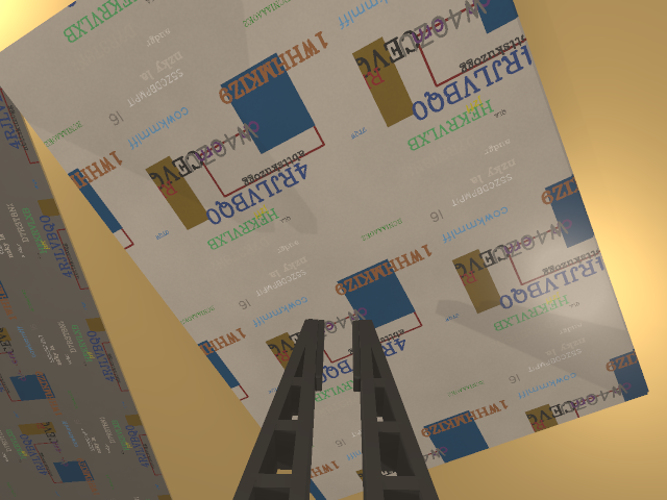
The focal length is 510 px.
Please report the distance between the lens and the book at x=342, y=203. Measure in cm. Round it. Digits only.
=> 18
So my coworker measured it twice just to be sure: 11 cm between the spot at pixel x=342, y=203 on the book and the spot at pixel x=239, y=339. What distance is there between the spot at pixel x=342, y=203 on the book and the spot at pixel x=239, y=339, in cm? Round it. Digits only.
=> 11
